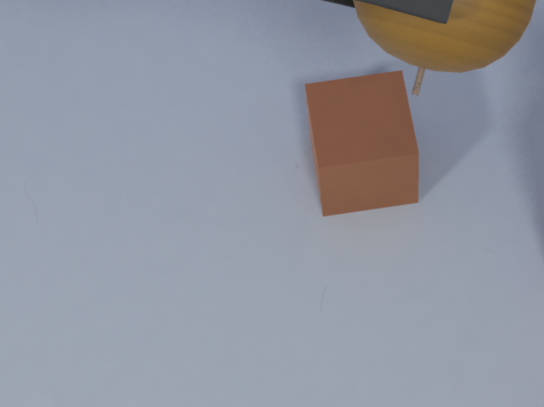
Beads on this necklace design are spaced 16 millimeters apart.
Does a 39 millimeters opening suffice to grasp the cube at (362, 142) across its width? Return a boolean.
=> False
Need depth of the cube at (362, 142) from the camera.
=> ~827 millimeters.
